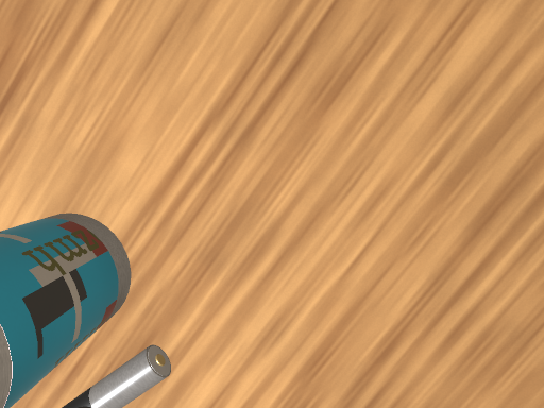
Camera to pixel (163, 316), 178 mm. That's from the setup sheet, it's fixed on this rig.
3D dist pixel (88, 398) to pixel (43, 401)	32 mm
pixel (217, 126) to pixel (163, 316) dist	79 mm
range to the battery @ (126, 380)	169 mm
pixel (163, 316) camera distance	178 mm
